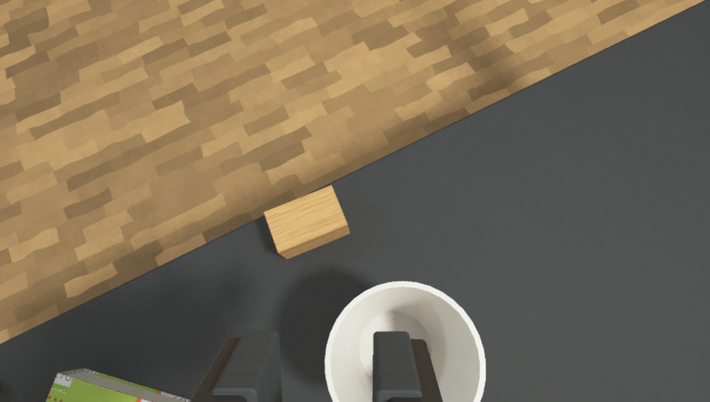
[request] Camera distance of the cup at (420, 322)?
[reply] I'd estimate 31.2 cm.
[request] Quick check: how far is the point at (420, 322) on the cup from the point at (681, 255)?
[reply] Roughly 21.5 cm.
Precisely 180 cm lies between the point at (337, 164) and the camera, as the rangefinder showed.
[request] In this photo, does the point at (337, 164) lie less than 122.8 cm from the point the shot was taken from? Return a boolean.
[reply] False
